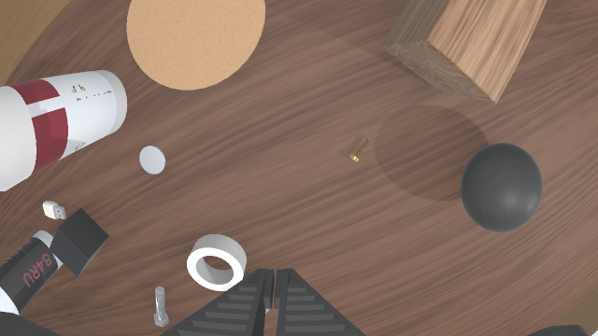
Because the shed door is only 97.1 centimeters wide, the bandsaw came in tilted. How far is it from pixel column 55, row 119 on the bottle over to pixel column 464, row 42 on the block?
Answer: 20.4 centimeters
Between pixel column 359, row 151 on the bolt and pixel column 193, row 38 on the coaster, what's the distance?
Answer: 13.6 centimeters
